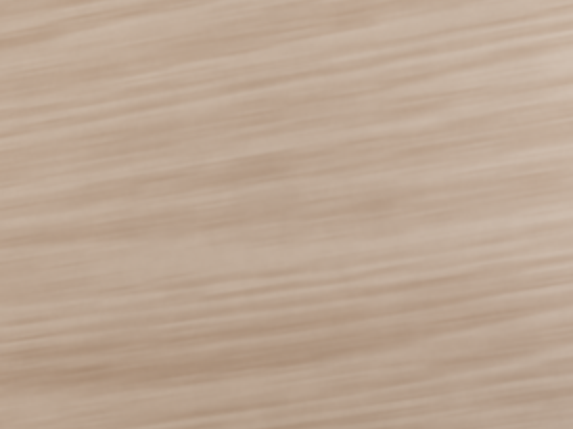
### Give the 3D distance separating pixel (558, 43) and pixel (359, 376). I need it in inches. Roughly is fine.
2 in

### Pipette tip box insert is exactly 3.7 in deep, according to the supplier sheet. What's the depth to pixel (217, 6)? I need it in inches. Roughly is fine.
5 in

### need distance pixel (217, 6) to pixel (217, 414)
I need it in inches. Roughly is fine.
2 in

